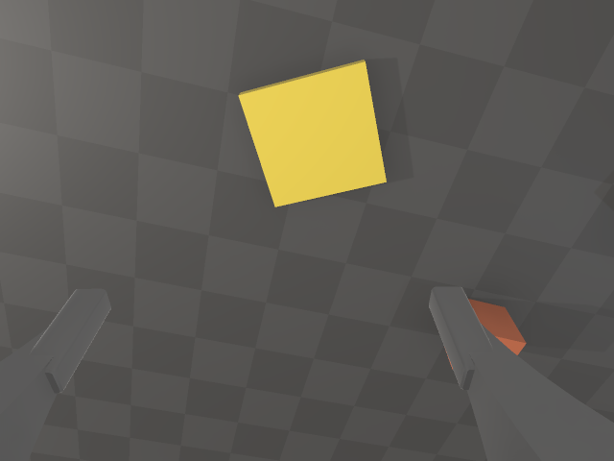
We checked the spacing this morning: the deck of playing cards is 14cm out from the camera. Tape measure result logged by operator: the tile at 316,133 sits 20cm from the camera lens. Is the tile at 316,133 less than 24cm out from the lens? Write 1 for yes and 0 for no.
1
